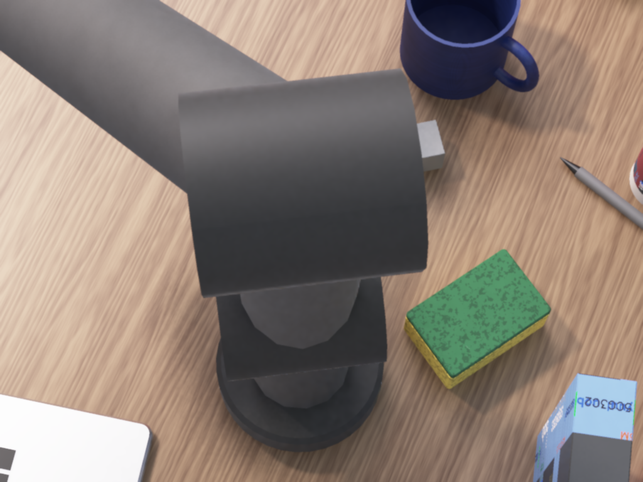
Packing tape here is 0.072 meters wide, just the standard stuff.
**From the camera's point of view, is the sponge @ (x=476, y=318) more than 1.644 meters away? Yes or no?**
No

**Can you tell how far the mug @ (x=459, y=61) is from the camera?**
Around 1.191 meters.

